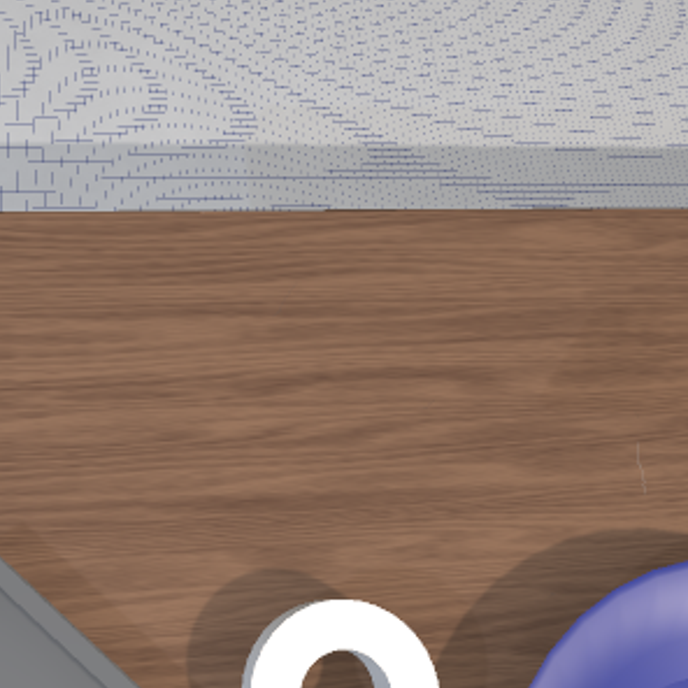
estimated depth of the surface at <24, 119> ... 41.3 in
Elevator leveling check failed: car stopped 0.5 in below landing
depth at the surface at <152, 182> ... 42.1 in
